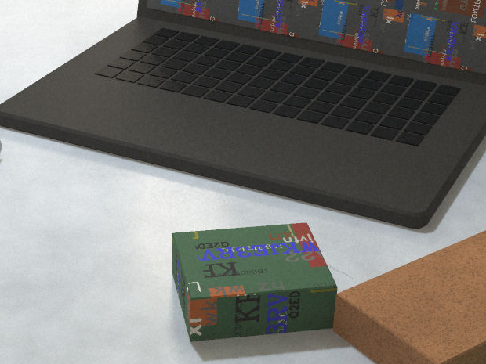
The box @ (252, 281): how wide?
roughly 8.6 centimeters
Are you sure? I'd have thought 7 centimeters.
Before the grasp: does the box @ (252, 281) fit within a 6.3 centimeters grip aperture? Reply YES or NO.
NO
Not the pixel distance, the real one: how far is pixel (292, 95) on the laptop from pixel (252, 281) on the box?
roughly 28.2 centimeters
